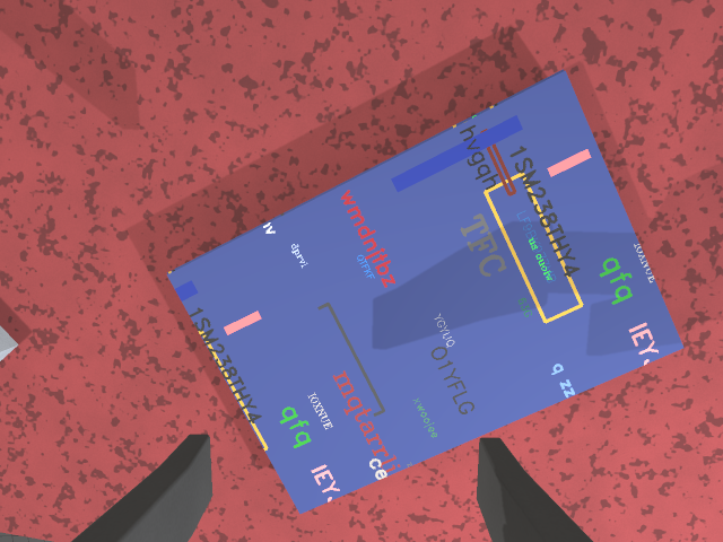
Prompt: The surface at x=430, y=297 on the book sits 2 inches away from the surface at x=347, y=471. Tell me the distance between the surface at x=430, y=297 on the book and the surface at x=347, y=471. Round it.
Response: 2 inches

